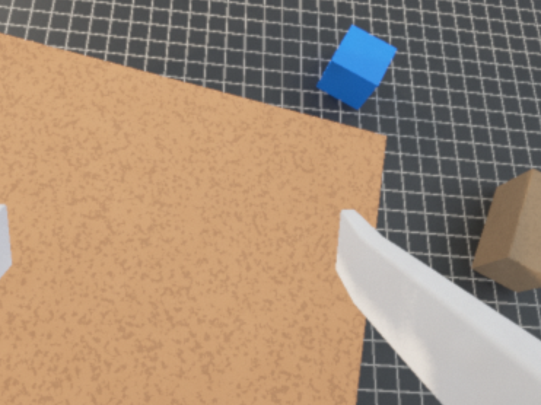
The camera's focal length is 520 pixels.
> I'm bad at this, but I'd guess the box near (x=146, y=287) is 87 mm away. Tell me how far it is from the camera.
232 mm.
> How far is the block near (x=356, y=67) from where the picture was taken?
365 mm.
